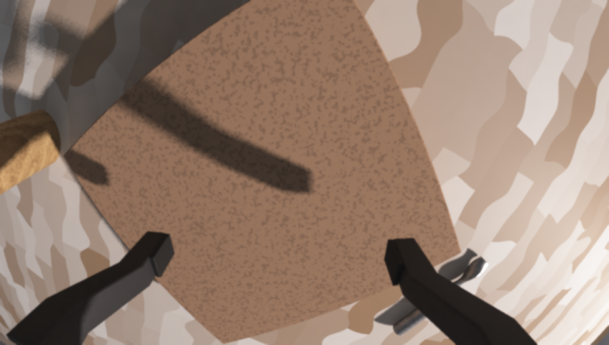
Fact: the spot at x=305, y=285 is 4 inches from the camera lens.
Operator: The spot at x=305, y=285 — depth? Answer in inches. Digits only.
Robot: 4
